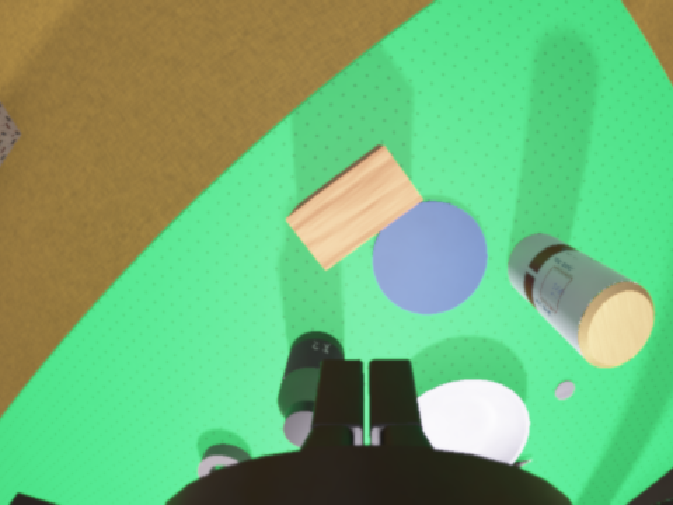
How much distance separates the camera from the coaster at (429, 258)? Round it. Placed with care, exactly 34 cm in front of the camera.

Depth: 34 cm.

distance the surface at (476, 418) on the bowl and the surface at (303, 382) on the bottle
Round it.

I get 18 cm.

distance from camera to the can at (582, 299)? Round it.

22 cm.

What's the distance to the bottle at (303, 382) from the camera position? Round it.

It's 29 cm away.

